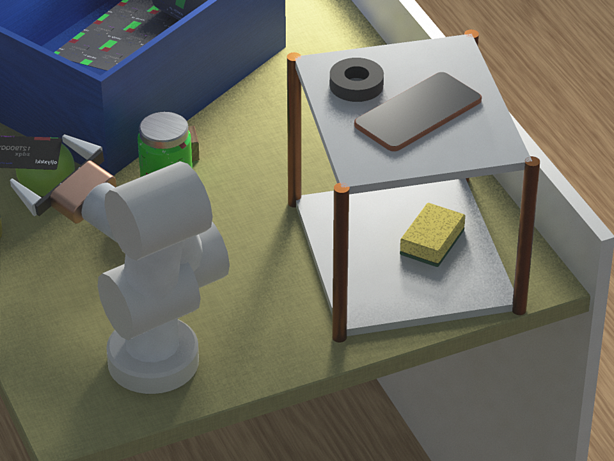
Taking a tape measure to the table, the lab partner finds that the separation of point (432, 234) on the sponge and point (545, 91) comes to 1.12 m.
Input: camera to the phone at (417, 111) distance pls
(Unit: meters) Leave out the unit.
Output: 1.93
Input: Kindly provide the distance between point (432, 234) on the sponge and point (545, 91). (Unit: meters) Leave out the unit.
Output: 1.12
